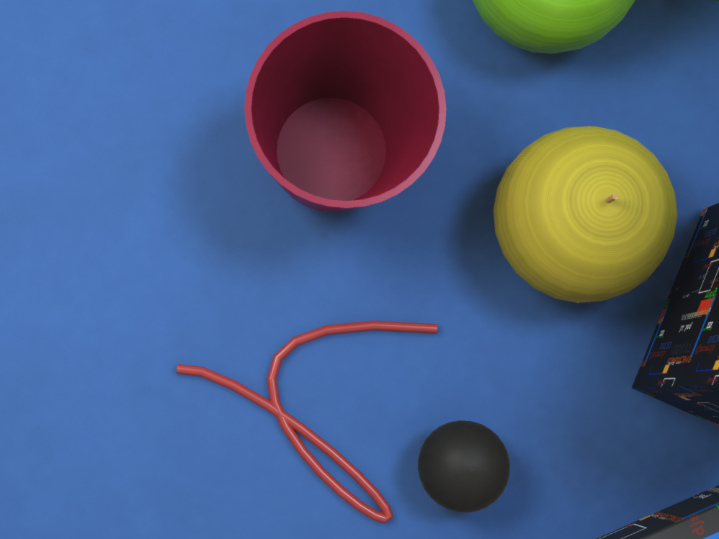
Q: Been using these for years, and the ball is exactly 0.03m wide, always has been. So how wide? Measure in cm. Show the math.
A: Real size = 3.0 cm (from the question)
So the width is 3.0 cm.
